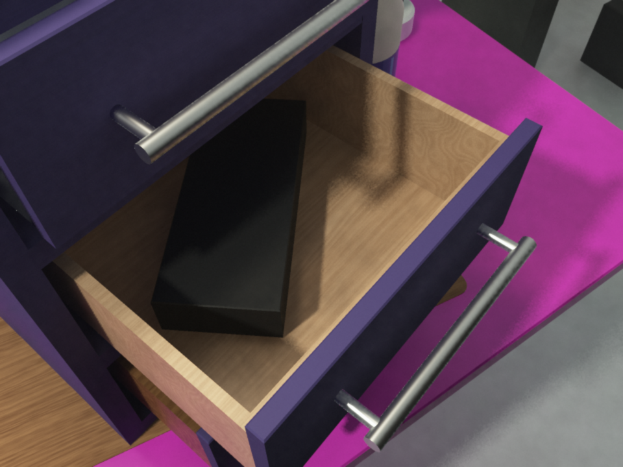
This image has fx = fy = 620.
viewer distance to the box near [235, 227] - 422 mm.
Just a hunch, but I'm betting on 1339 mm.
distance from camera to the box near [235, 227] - 422 mm.
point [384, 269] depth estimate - 347 mm.
